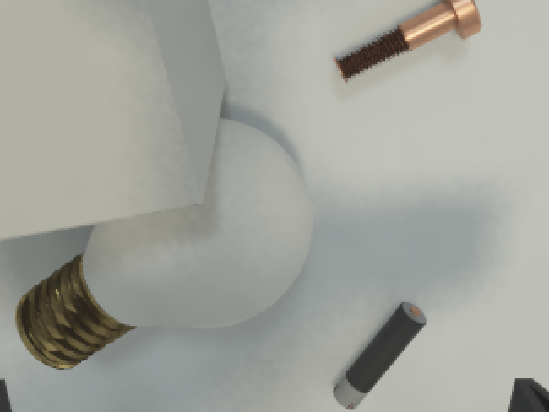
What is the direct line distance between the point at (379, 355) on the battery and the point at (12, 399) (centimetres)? 13.2
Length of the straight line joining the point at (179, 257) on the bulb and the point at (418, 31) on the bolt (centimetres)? 8.3
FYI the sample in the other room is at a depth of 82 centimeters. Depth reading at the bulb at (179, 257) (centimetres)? 13.9
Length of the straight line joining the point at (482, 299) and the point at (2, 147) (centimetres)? 16.7
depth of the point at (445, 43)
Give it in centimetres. 16.9
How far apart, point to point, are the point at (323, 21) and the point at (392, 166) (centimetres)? 5
